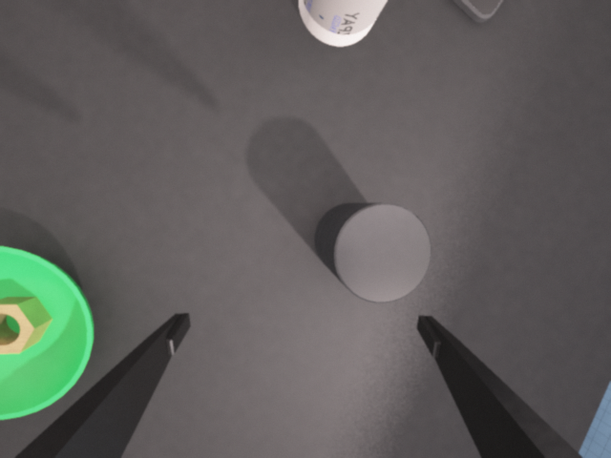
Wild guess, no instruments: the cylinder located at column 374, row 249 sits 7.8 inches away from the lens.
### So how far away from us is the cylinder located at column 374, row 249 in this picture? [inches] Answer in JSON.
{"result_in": 6.5}

